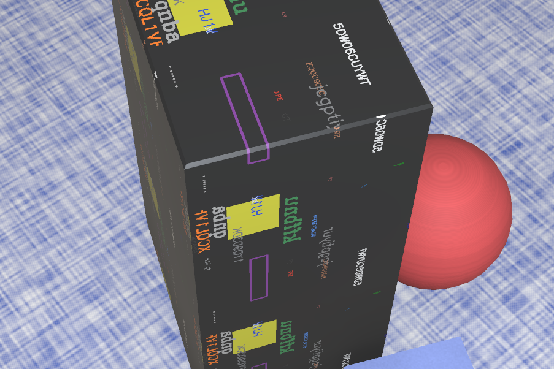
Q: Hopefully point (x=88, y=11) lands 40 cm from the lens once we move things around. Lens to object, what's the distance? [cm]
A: 49.2
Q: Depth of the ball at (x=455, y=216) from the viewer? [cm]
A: 37.1
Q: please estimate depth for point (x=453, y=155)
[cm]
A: 37.9
